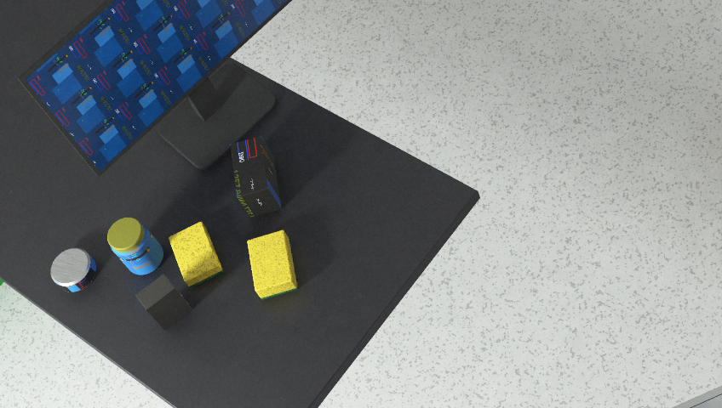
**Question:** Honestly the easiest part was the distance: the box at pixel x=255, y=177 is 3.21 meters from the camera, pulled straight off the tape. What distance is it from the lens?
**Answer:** 3.21 meters from the camera.

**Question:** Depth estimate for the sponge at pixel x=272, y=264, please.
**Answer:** That's 3.14 meters.

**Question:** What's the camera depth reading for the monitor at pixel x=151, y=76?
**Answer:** Depth: 3.2 meters.

